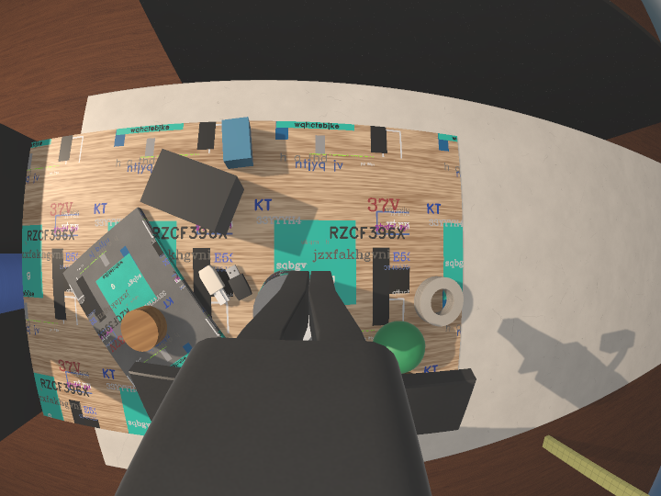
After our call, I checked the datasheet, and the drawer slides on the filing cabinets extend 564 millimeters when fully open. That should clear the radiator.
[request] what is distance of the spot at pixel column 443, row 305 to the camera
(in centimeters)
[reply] 38.7
